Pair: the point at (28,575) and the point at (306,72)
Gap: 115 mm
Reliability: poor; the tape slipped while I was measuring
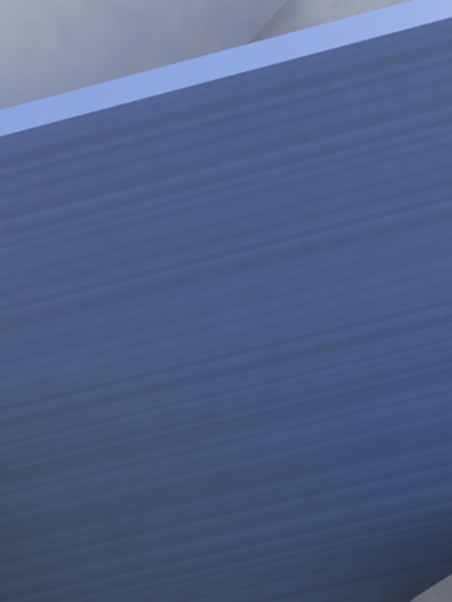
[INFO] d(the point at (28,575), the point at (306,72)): 147 mm
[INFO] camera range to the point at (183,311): 291 mm
